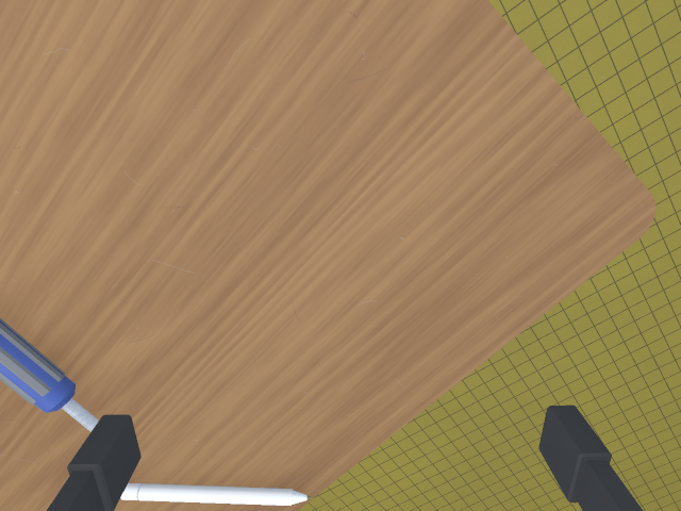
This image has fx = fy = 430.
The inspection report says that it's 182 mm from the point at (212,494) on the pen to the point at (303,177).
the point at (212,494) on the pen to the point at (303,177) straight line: 182 mm
